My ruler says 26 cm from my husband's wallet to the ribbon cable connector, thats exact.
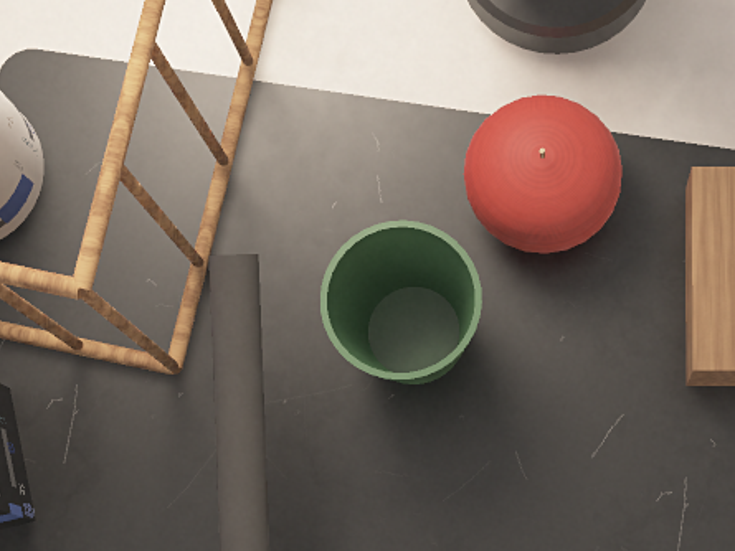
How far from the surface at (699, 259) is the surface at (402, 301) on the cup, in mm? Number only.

150

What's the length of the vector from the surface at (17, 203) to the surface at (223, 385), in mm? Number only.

176

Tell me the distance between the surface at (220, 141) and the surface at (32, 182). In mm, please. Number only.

95

